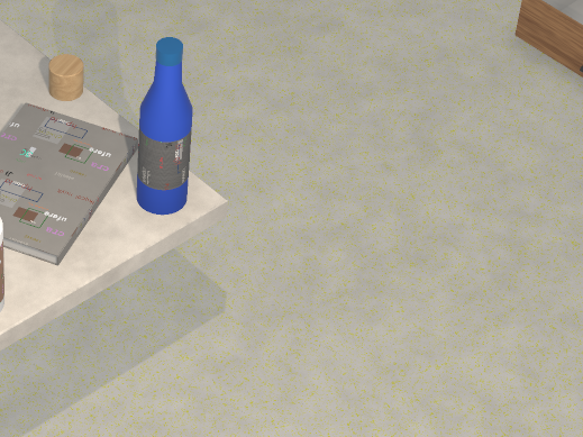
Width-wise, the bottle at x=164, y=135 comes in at 0.06 metres.
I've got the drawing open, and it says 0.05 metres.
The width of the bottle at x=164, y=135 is 0.05 metres.
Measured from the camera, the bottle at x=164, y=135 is 2.09 metres away.
